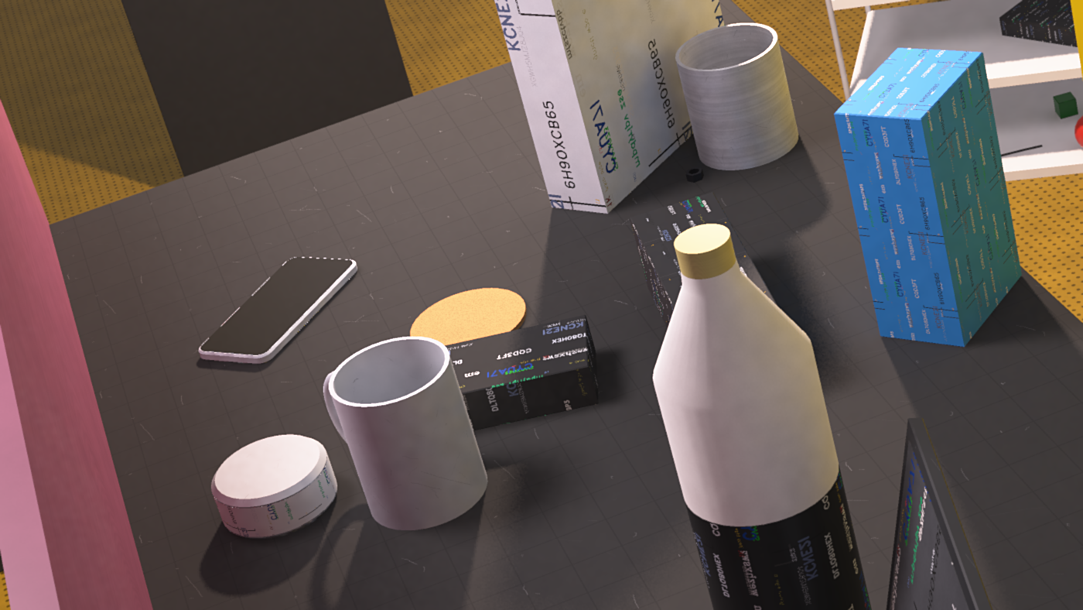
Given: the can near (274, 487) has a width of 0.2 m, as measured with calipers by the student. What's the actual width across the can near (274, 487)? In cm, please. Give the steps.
Physical size = 20.0 cm, as given
There's nothing to calculate: the width is 20.0 cm.
